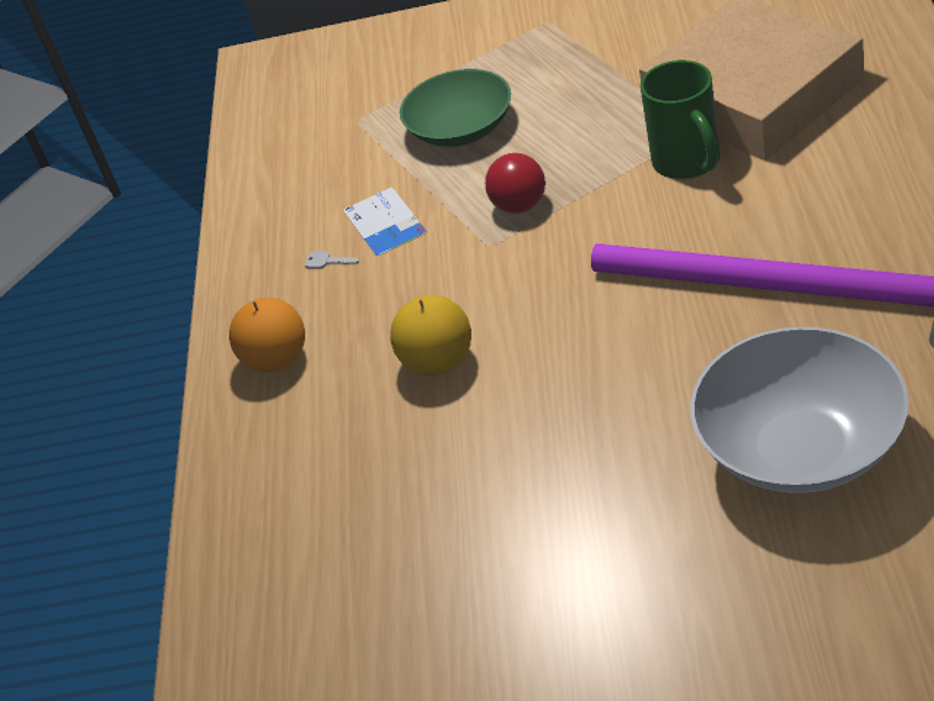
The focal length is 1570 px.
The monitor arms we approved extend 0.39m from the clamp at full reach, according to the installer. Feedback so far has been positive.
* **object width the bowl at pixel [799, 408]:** 0.16m
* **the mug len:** 0.11m
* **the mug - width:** 0.06m
